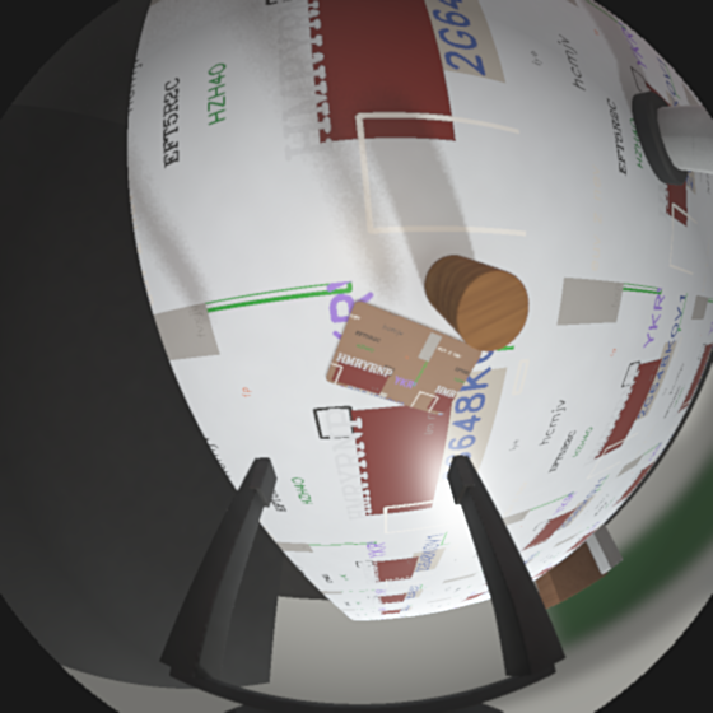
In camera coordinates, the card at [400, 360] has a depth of 0.156m.
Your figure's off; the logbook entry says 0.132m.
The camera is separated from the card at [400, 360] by 0.132m.
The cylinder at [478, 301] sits 0.077m from the camera.
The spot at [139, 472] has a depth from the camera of 0.329m.
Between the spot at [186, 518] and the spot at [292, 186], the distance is 0.635m.
